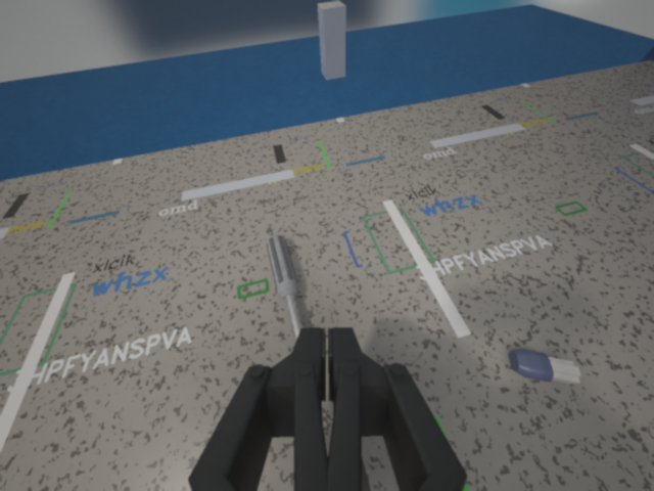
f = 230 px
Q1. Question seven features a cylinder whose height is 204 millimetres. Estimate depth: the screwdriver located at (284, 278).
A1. Around 177 millimetres.

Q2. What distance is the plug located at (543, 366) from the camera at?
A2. About 140 millimetres from the camera.

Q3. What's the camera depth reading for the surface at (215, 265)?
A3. The surface at (215, 265) sits about 207 millimetres away.

